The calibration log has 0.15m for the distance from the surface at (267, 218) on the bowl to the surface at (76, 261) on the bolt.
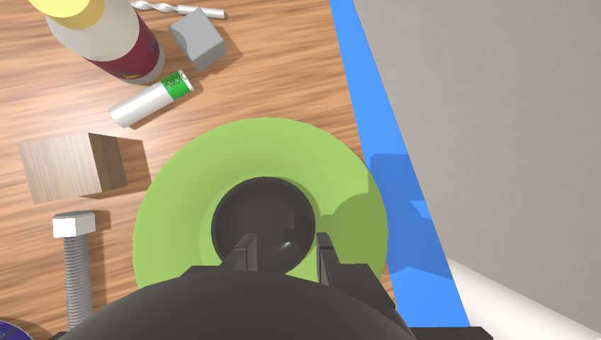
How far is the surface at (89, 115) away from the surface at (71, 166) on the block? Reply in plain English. Going straight from the surface at (71, 166) on the block to the surface at (89, 115) covers 0.059m.
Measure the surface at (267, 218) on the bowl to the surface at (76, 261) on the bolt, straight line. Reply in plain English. Measured in 3D, the distance from the surface at (267, 218) on the bowl to the surface at (76, 261) on the bolt is 0.15m.
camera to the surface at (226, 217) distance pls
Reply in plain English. The distance from the camera to the surface at (226, 217) is 0.235m.
